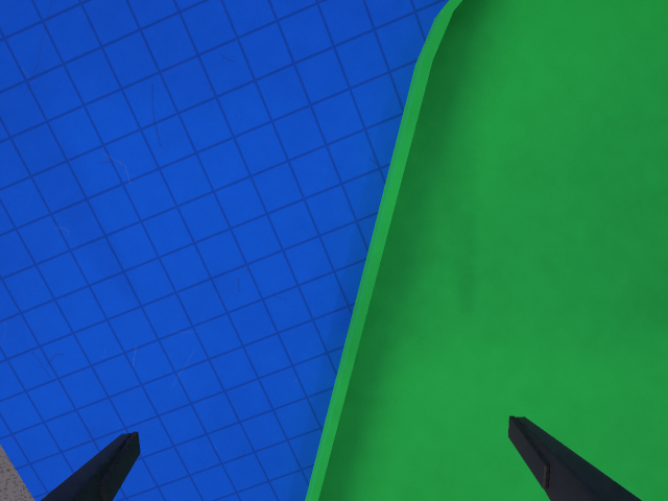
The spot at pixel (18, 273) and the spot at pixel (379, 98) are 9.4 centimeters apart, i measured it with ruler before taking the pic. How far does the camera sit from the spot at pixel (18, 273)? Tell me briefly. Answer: 11.4 centimeters.
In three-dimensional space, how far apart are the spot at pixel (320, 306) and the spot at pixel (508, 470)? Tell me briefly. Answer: It comes to 6.4 centimeters.
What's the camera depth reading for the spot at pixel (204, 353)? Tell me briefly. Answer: 11.8 centimeters.
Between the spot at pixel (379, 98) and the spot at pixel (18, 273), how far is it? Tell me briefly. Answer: Based on your figure, 9.4 centimeters.
